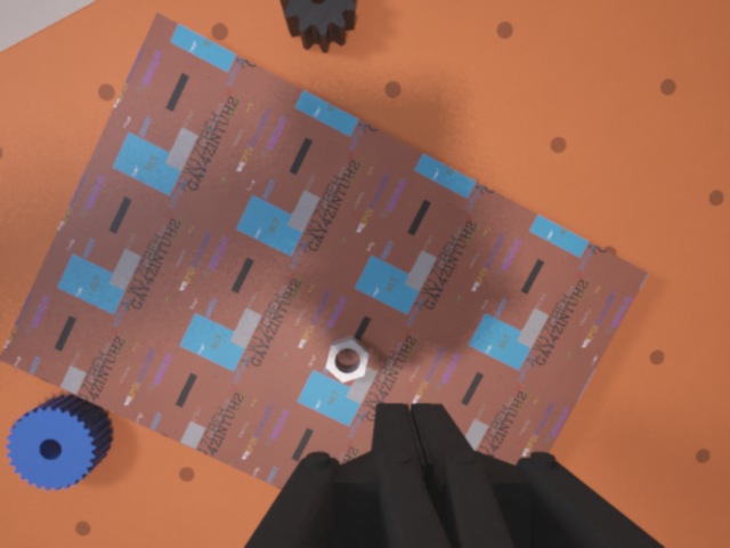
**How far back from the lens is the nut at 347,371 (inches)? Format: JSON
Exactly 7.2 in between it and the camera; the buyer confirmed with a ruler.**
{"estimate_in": 7.2}

